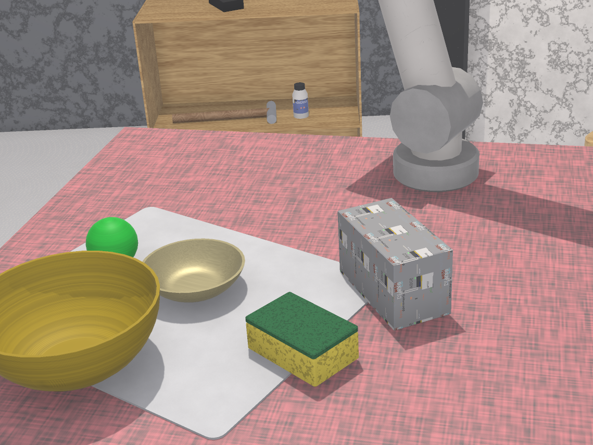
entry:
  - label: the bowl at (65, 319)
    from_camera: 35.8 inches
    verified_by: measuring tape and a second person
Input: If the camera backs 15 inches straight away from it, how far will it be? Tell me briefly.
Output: That comes to 50.8 inches.
